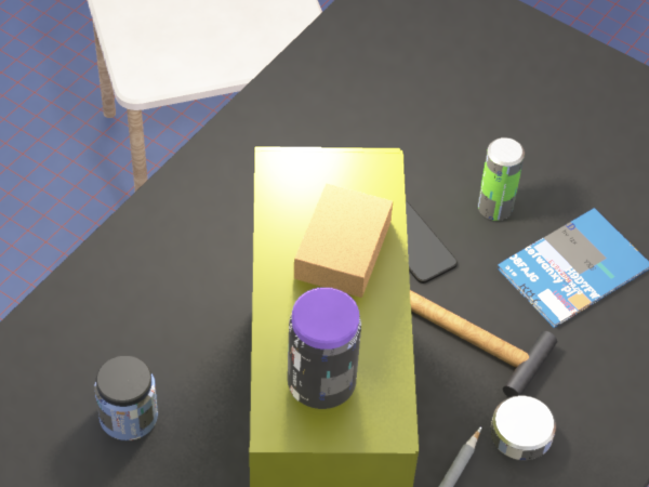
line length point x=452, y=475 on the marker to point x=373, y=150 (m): 0.45
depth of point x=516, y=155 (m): 2.26
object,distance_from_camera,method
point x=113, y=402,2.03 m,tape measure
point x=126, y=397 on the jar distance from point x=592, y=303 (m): 0.69
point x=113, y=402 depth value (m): 2.03
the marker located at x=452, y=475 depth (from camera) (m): 2.07
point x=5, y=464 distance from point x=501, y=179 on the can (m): 0.8
